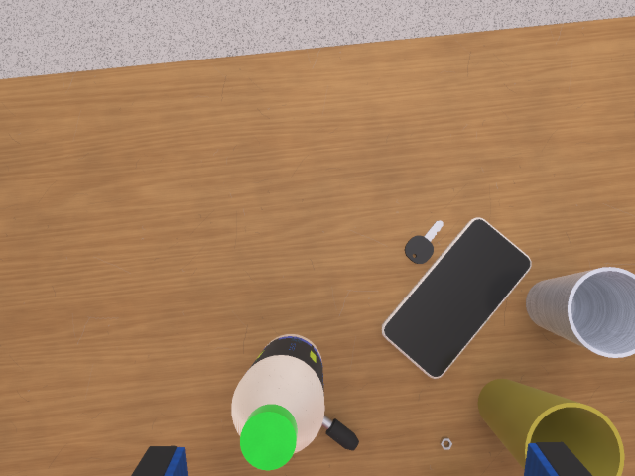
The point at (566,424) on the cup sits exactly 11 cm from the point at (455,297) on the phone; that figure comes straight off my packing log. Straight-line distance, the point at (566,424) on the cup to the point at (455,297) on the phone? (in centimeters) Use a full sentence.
Measured in 3D, the distance from the point at (566,424) on the cup to the point at (455,297) on the phone is 11 cm.
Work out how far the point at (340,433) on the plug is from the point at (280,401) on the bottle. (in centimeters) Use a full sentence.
The direct distance between the point at (340,433) on the plug and the point at (280,401) on the bottle works out to 13.5 cm.
